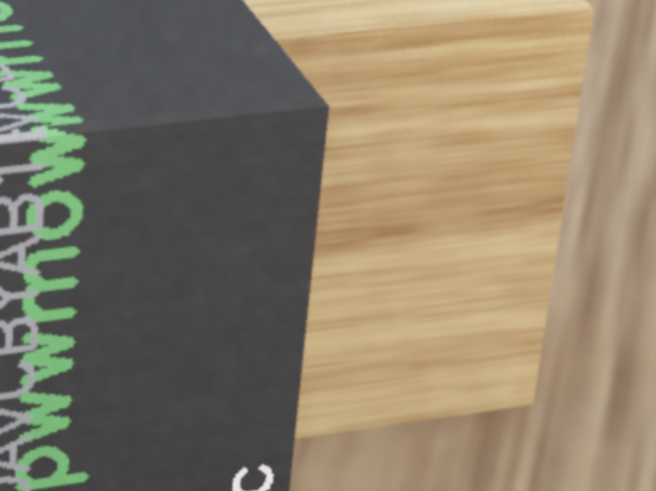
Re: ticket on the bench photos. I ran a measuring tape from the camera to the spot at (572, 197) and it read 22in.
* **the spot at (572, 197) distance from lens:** 22in
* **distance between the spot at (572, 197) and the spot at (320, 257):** 4in
